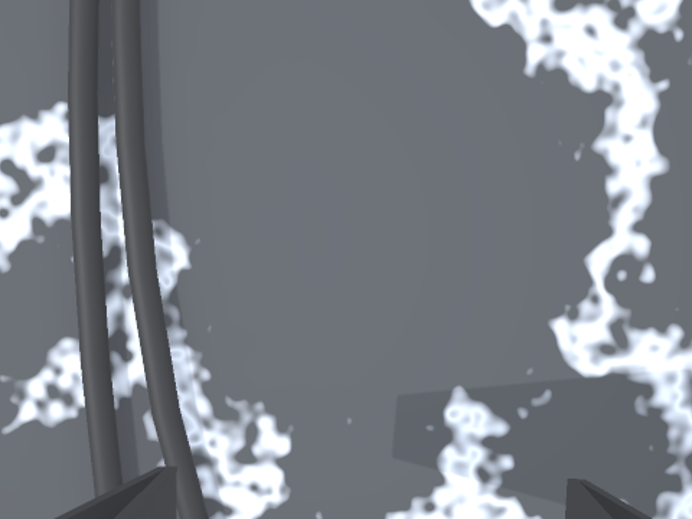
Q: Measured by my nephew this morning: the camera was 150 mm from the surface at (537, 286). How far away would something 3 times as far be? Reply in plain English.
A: That comes to 450 mm.
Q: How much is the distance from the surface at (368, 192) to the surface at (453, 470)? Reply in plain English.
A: It comes to 61 mm.
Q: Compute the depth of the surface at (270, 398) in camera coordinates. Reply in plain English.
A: The depth is 153 mm.
